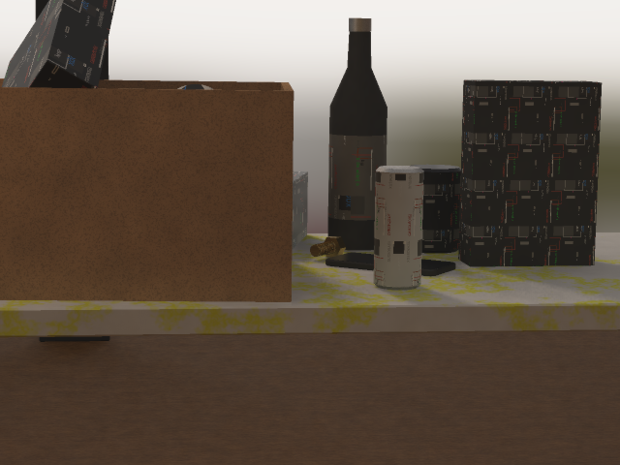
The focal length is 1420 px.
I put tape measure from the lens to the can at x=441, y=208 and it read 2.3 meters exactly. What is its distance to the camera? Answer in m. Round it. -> Depth: 2.3 meters.
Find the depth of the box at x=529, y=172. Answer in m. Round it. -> 2.2 meters.
